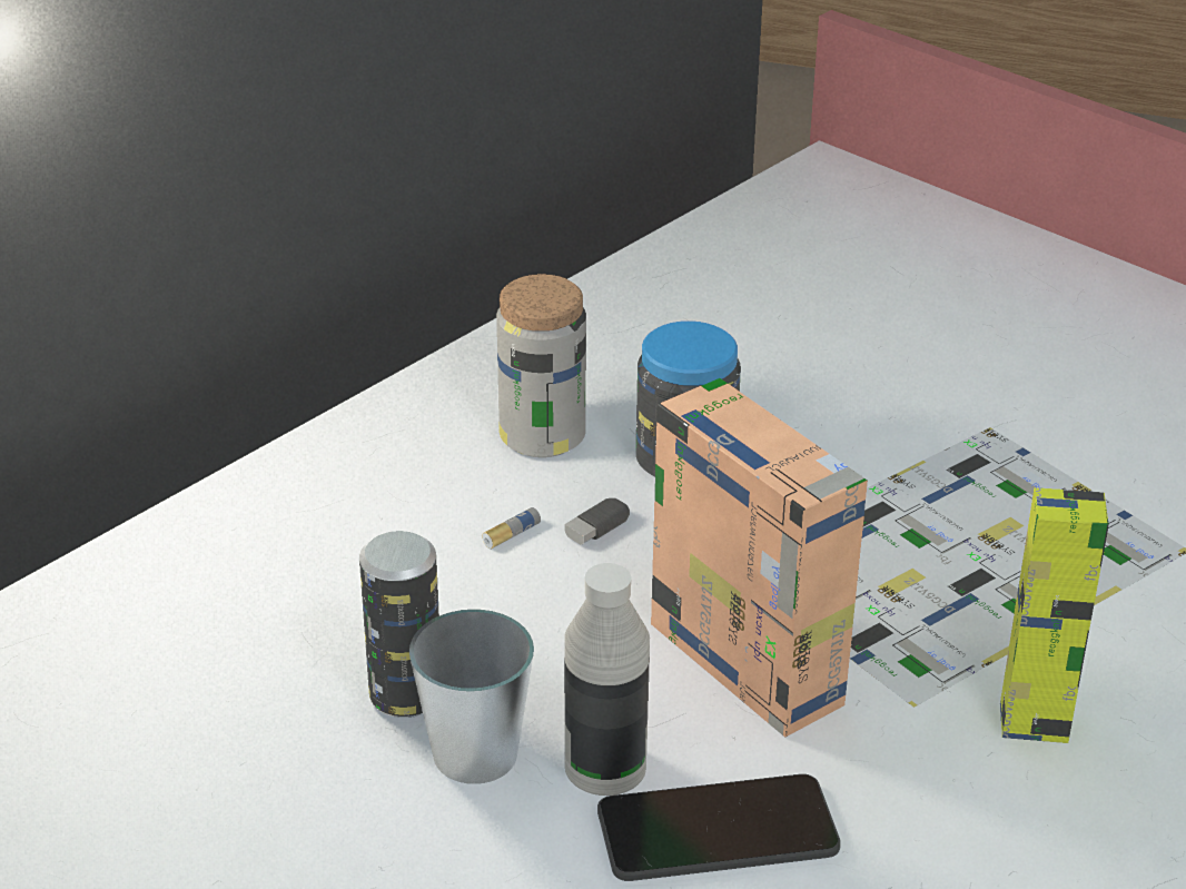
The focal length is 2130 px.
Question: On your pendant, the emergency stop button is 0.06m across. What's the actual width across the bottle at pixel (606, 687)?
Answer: 0.05m

